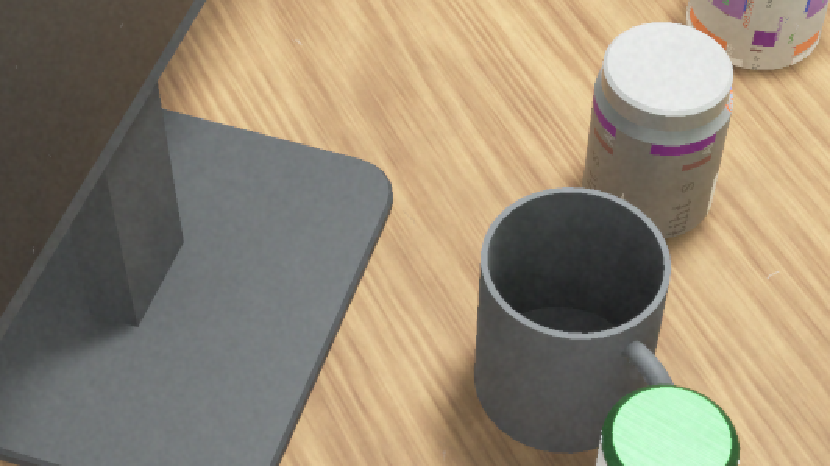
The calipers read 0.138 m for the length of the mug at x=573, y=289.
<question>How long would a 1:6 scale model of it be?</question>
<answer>0.023 m</answer>
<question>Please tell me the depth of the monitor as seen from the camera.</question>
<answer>0.678 m</answer>
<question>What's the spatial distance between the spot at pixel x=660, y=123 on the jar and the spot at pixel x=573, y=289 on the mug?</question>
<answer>0.104 m</answer>
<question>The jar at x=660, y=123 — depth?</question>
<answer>0.884 m</answer>
